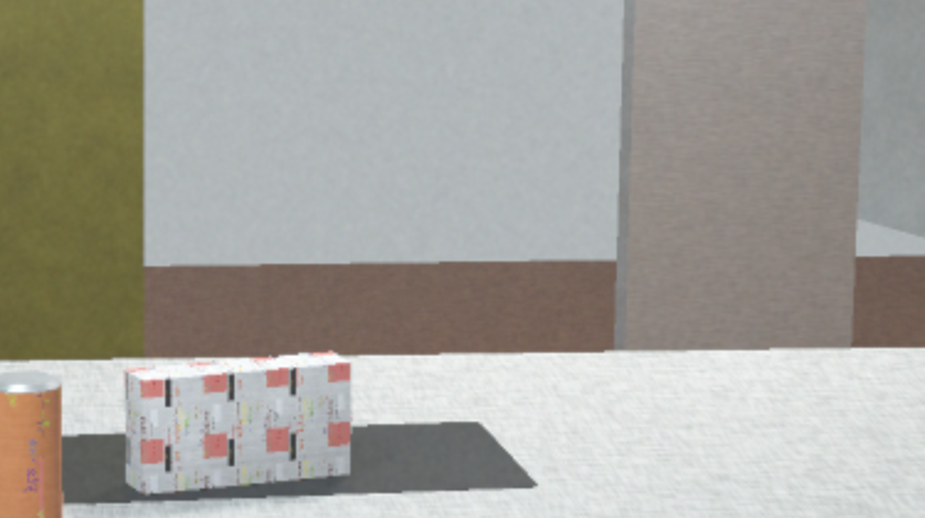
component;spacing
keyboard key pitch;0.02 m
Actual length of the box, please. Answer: 0.18 m
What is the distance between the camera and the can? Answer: 2.61 m
